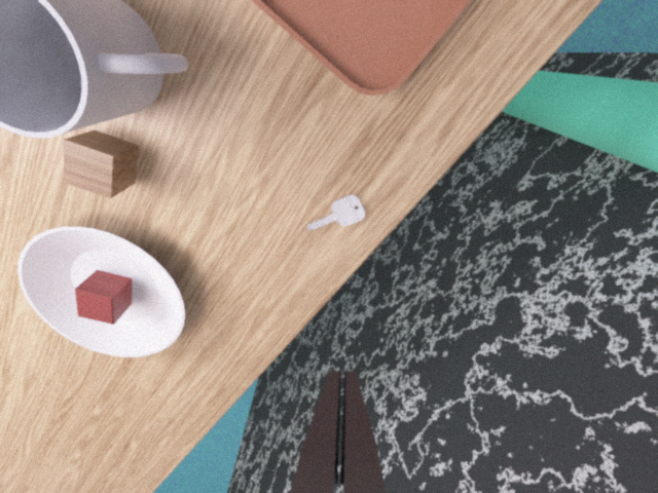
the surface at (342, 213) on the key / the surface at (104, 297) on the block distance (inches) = 9.5
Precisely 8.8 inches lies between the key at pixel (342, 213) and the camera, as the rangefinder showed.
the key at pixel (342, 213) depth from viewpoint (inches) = 8.8
